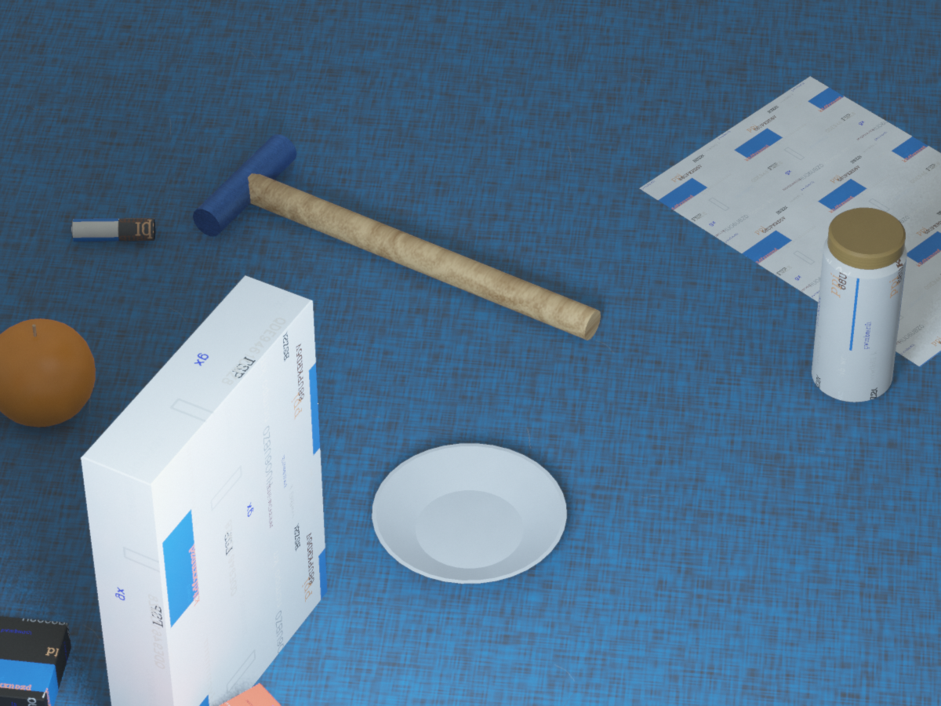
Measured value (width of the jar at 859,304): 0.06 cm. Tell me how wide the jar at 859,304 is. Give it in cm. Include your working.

0.06 cm can't be right, so I'll go by the picture.
Depth ≈ 236.9 cm
Edges: (819, 300), (899, 309)
Apparent size = √((899 − 819)² + (309 − 300)²) = 81 px
Focal length ≈ 3200 px
Real size = depth × apparent size ÷ focal length = 236.9 × 81 ÷ 3200 = 6.0 cm
